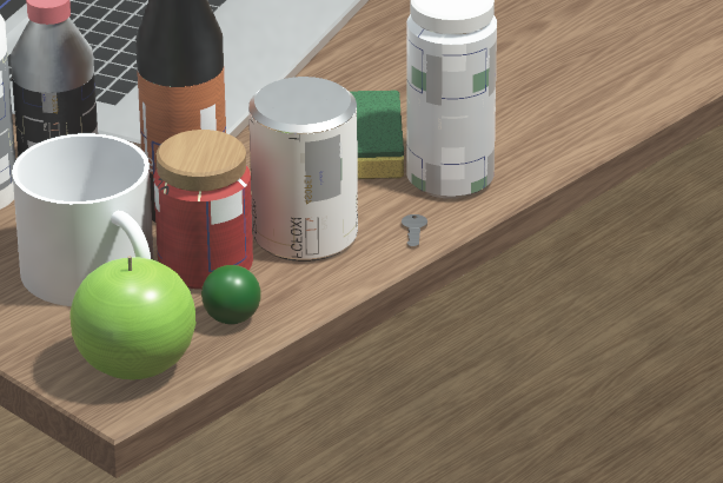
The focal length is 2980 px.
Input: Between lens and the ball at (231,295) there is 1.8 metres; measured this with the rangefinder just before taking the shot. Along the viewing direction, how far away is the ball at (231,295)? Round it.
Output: 1.8 metres
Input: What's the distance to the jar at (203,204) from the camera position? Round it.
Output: around 1.8 metres
